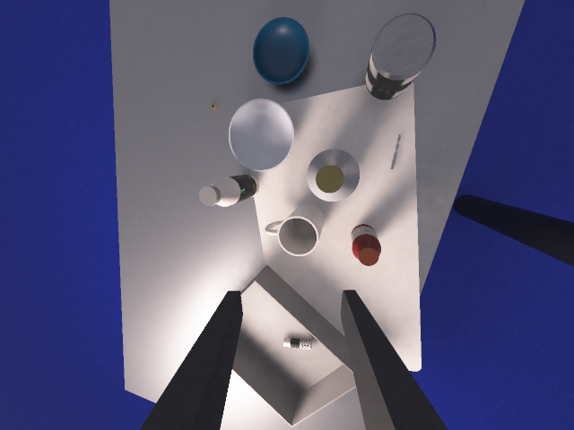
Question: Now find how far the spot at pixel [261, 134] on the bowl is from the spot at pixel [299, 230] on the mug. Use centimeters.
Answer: roughly 21 centimeters

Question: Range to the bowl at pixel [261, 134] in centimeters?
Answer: It's about 45.9 centimeters away.

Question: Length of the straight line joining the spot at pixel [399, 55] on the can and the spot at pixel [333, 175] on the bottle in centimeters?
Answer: Estimated: 18.8 centimeters.

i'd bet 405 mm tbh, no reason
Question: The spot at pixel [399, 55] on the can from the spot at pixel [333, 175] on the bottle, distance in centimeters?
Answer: 18.8 centimeters

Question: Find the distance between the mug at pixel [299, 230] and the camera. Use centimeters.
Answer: Roughly 48.4 centimeters from the viewpoint.

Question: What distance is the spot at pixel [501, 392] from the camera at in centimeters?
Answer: Depth: 112.5 centimeters.

